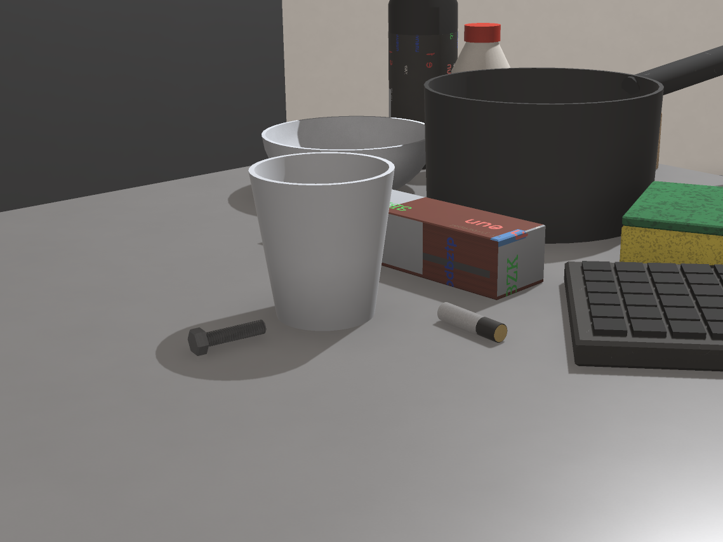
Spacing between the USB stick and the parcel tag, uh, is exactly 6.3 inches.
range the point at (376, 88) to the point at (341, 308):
155.5 inches
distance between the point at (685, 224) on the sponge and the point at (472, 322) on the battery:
6.4 inches
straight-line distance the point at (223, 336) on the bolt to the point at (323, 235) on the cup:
2.9 inches
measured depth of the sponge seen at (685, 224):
25.7 inches
